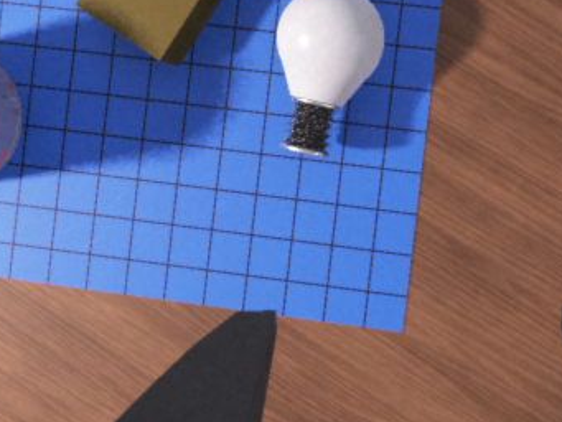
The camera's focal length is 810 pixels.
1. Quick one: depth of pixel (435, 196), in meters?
0.417 meters
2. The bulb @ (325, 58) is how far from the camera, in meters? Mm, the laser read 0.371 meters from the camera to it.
0.371 meters
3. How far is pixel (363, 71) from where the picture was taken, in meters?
0.381 meters
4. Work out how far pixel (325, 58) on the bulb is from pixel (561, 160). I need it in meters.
0.135 meters
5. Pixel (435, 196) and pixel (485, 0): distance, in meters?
0.105 meters
